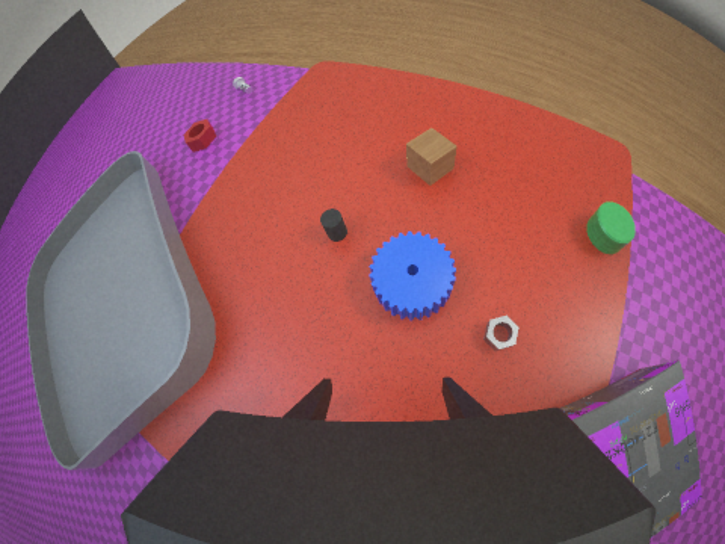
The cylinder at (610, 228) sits 0.18 m from the camera.
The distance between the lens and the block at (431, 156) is 0.217 m.
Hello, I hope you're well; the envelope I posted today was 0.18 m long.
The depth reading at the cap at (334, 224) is 0.214 m.
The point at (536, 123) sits 0.25 m from the camera.
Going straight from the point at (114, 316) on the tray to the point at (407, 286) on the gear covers 0.273 m.
